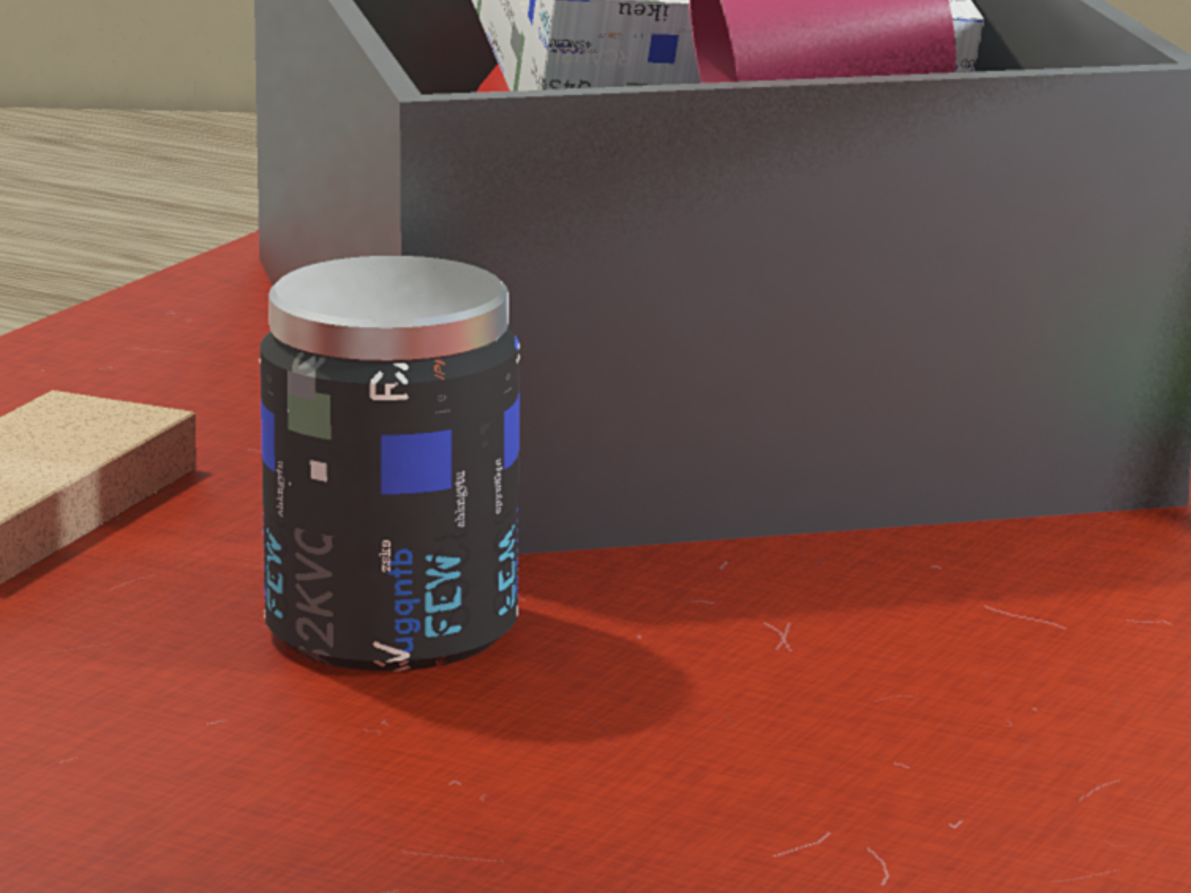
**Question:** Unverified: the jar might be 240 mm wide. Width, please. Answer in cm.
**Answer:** roughly 8 cm

